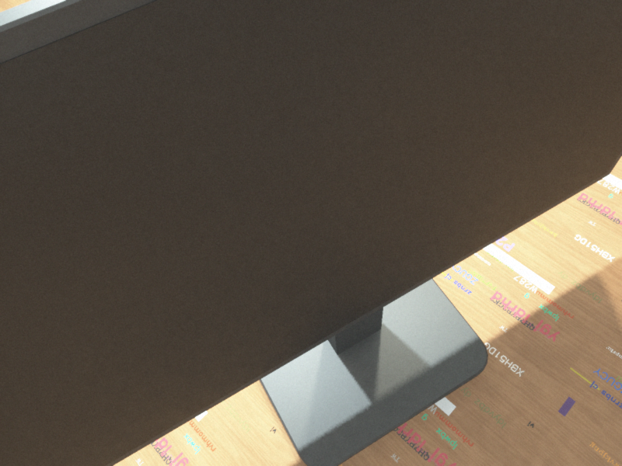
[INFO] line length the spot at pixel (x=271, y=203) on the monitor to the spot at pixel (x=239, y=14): 10.7 centimeters.
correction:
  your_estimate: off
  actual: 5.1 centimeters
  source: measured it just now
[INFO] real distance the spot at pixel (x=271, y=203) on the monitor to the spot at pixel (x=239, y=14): 5.1 centimeters.
